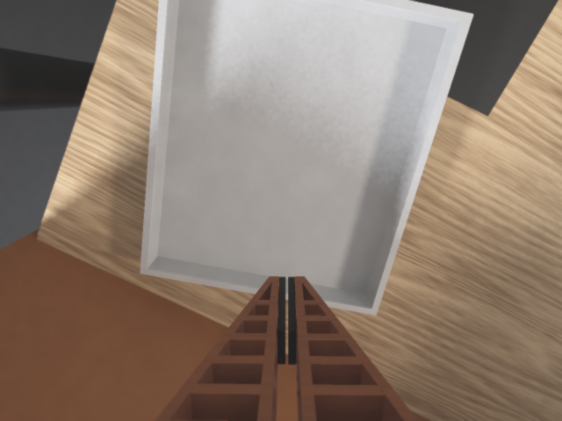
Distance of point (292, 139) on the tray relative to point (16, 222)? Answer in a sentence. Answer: It's about 1398 millimetres.
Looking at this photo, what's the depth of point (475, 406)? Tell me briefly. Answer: Close to 495 millimetres.
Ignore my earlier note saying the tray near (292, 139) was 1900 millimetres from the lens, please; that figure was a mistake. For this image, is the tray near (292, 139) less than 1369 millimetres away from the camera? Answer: Yes
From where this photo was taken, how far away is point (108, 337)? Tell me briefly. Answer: Around 357 millimetres.
